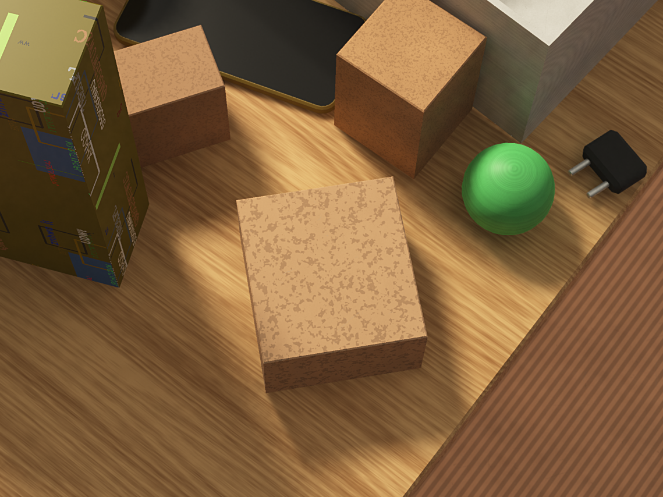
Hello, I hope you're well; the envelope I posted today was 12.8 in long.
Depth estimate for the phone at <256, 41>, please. The depth is 38 in.
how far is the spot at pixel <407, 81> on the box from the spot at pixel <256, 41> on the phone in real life I'd say 5.7 in.
